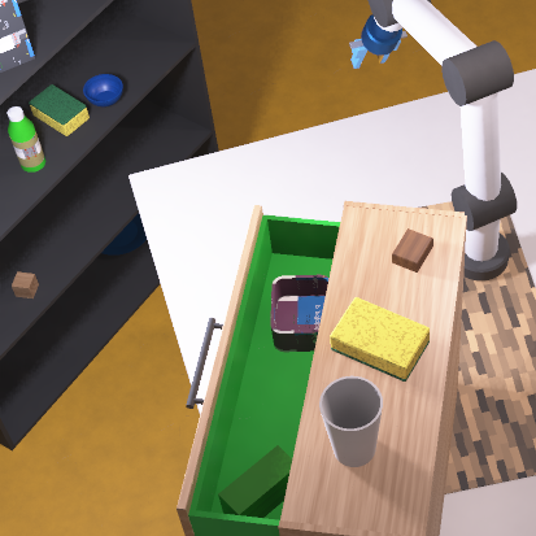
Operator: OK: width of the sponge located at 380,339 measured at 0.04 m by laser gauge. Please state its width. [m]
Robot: 0.04 m
